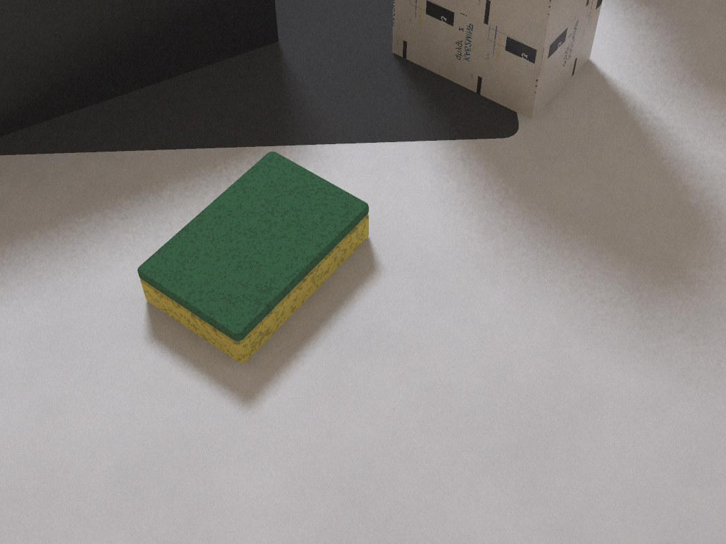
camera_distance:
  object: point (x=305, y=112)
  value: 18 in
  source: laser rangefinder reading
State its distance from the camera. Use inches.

18 in.

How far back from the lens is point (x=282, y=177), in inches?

16 in.

